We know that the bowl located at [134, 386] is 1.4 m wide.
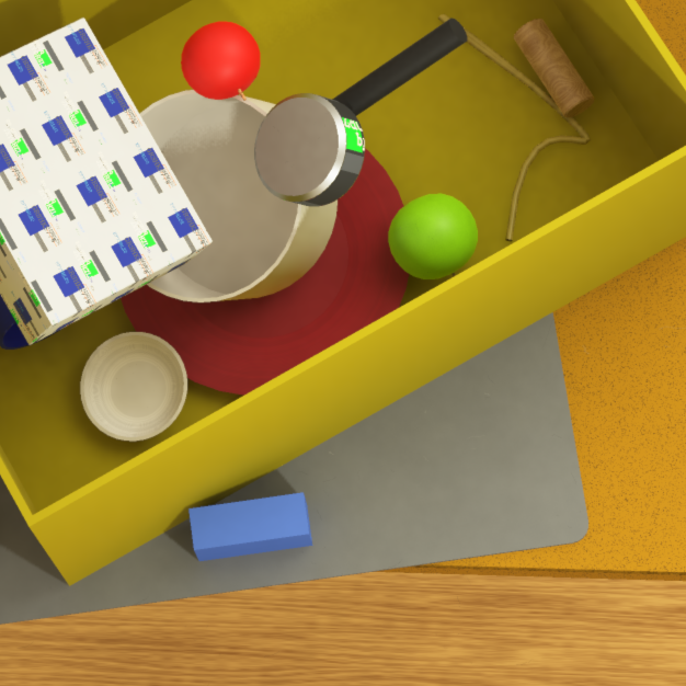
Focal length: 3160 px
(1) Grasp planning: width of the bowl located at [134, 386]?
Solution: About 0.09 m, going by the photo. Is 1.4 m a typo?
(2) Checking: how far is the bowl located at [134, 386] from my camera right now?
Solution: Somewhere near 2.59 m.
